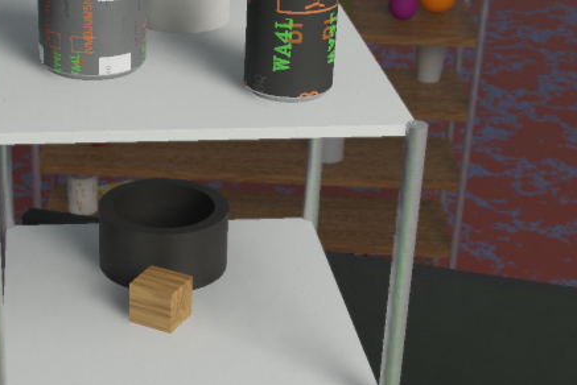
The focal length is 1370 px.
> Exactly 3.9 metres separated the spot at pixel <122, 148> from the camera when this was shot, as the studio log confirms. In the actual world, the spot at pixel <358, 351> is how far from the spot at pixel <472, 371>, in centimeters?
40.2 centimeters
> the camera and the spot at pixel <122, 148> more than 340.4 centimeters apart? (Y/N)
Y
